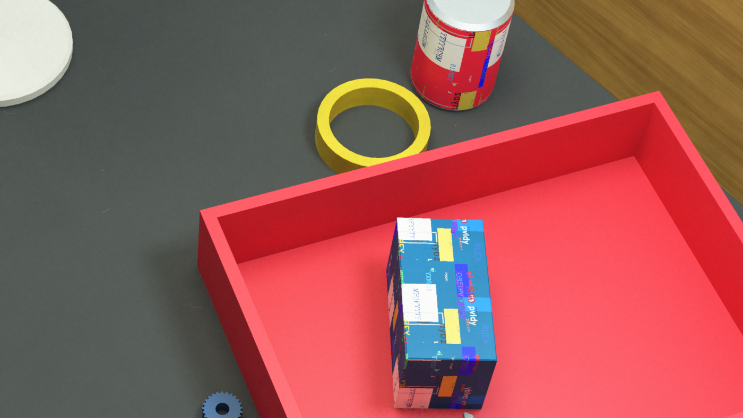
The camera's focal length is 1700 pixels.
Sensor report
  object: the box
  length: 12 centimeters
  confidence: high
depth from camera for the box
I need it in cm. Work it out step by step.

Real size = 12.0 cm (given)
Endpoints: (436, 219), (447, 408)
Size in the image = sqrt((447 - 436)^2 + (408 - 219)^2) = 189 px
Distance from the camera = focal length * real size / size in the image = 1700 * 12.0 / 189 = 107.9 cm
